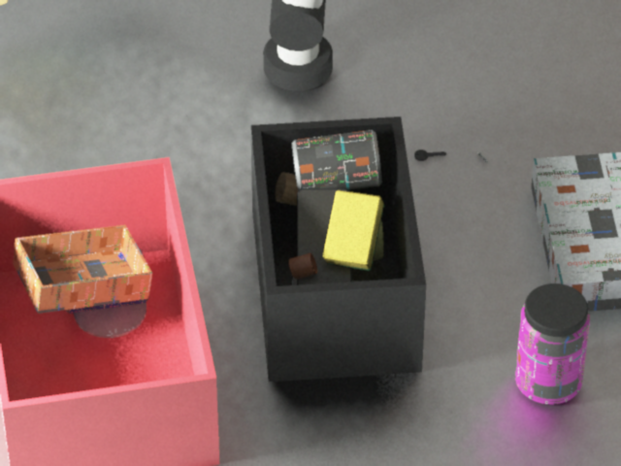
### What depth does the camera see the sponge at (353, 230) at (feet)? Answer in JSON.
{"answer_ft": 11.3}

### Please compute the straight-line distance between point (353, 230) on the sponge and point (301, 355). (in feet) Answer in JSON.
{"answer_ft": 0.6}

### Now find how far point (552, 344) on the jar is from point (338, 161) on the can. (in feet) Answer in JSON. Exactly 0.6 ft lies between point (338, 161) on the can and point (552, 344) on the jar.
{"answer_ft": 0.6}

